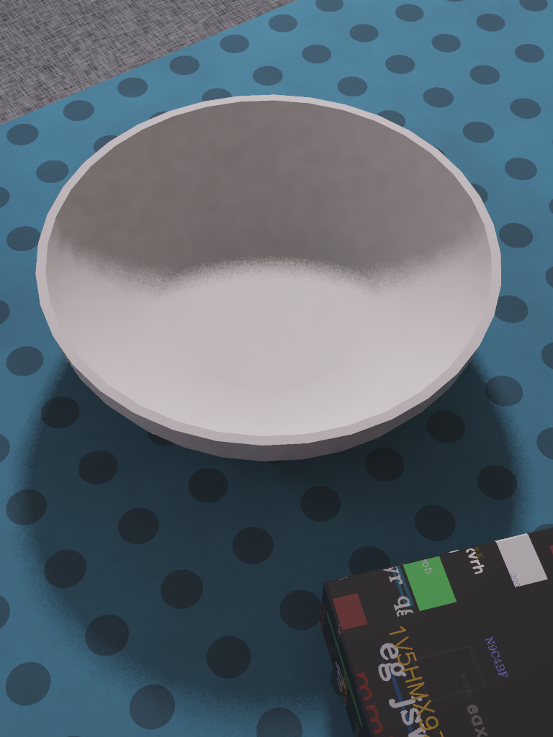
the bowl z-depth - 38.8 centimeters
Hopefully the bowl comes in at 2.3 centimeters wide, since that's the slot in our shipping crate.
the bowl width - 14.2 centimeters
